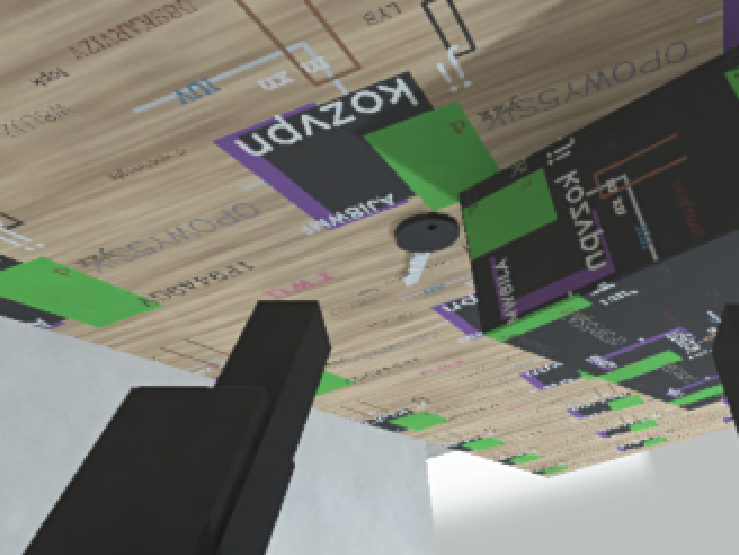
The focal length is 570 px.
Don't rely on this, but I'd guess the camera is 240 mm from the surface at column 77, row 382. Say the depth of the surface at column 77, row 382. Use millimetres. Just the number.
544
